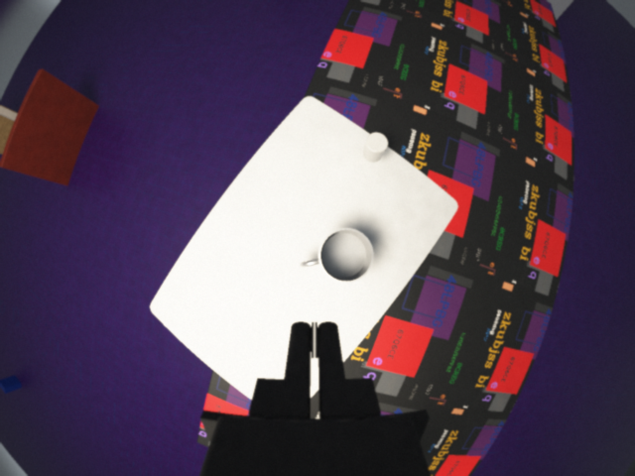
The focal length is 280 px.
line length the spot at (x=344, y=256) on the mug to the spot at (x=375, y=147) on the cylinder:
214 mm
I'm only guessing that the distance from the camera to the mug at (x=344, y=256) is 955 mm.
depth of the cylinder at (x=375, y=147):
484 mm
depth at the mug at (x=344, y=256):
532 mm
